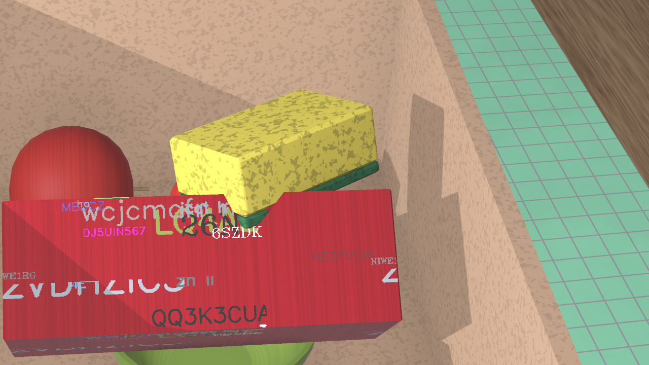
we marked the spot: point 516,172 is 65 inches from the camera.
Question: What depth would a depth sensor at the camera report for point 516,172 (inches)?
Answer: 65 inches

